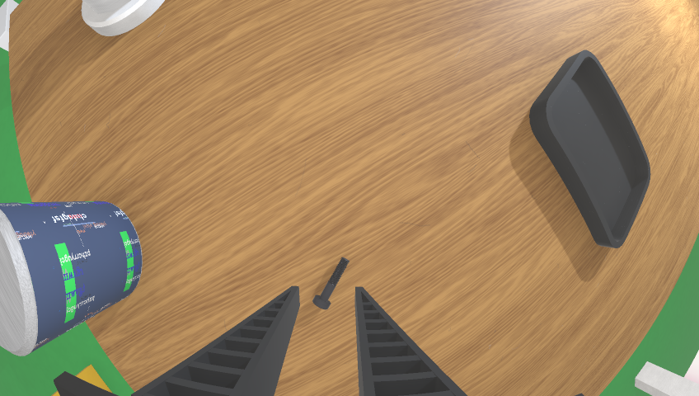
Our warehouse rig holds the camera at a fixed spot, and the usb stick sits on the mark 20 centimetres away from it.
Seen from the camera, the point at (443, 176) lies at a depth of 20 centimetres.
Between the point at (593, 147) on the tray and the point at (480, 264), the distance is 17 centimetres.
